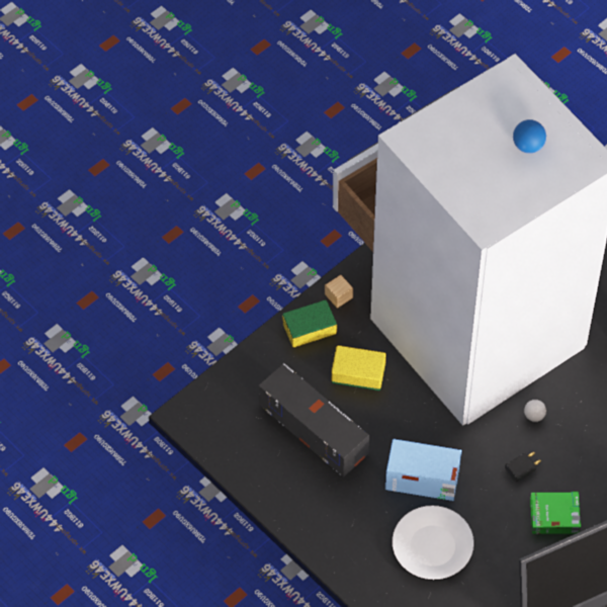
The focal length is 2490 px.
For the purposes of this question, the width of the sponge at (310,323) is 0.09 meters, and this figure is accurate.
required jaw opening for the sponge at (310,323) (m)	0.09
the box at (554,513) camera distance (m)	4.5
